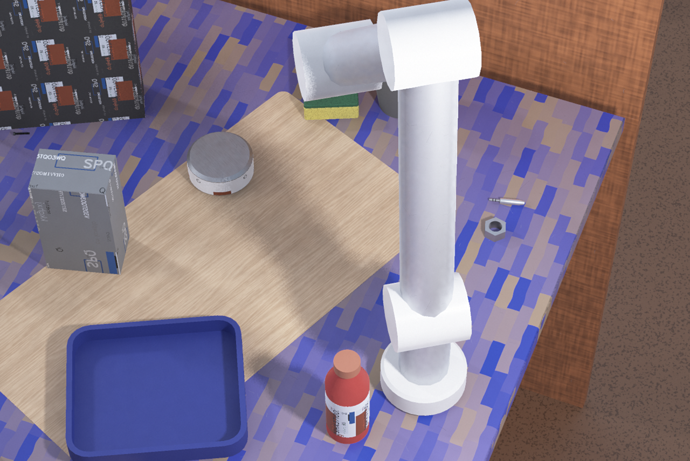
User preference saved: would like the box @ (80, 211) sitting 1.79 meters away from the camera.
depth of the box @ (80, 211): 2.05 meters
